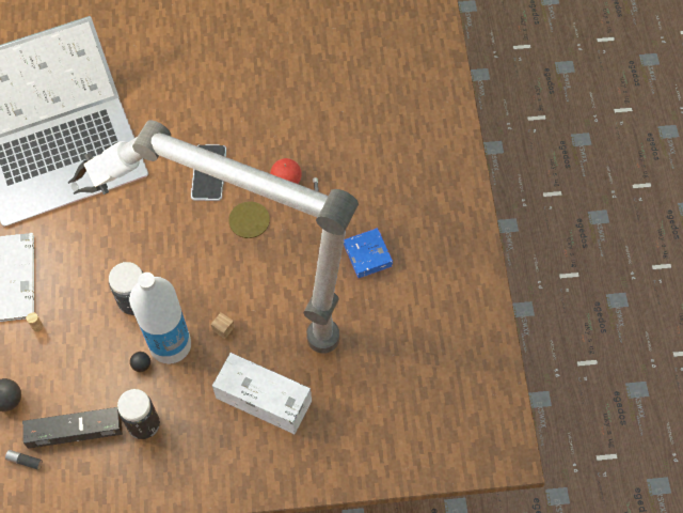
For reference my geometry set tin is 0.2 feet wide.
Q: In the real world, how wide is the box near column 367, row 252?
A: ~0.3 feet
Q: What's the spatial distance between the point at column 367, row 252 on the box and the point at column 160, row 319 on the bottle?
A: ~1.6 feet
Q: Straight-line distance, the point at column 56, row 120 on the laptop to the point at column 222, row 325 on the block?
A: ~2.2 feet
